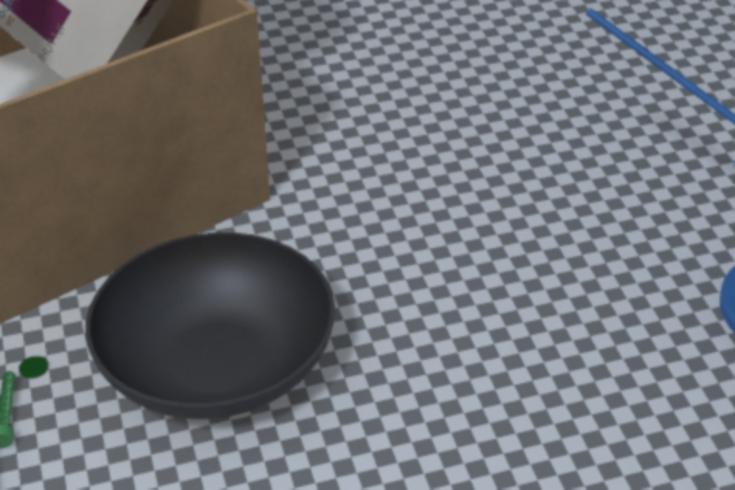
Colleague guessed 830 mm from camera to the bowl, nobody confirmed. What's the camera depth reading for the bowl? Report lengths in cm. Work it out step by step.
Real size ≈ 15.8 cm
Edges: (86, 325), (332, 325)
Apparent size = 332 − 86 = 246 px
Focal length ≈ 1480 px
Depth = focal length × real size / apparent size = 1480 × 15.8 / 246 = 95.1 cm
